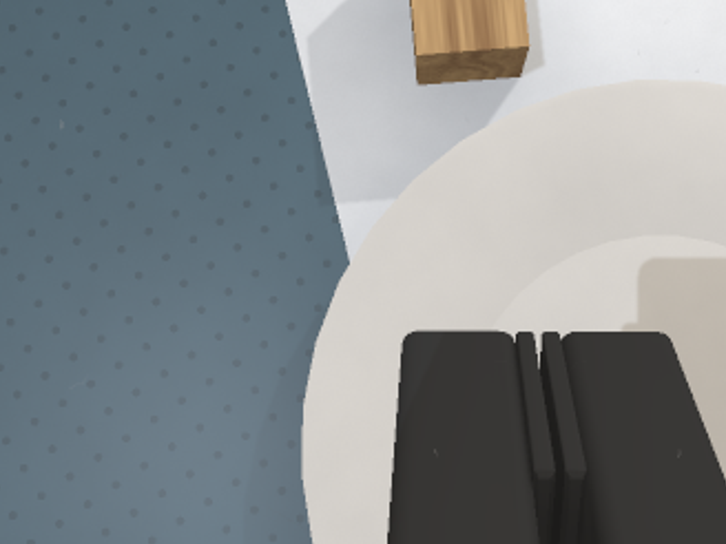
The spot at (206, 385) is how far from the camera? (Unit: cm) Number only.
35.5
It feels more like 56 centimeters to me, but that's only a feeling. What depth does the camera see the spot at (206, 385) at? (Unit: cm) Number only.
35.5
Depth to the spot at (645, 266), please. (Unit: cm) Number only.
34.6
